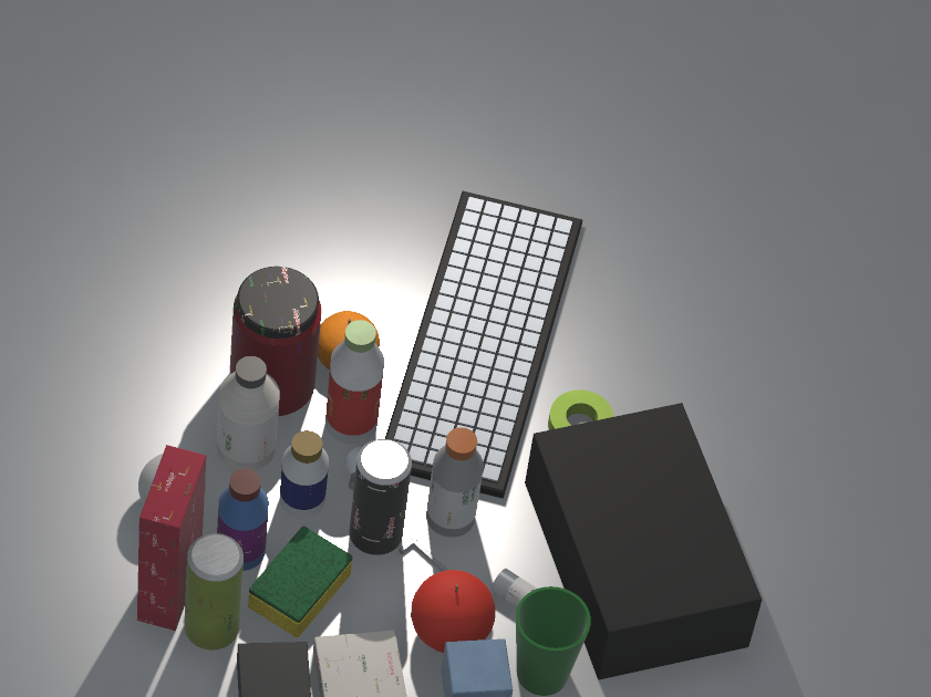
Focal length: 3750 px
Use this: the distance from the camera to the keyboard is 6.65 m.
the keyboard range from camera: 6.65 m
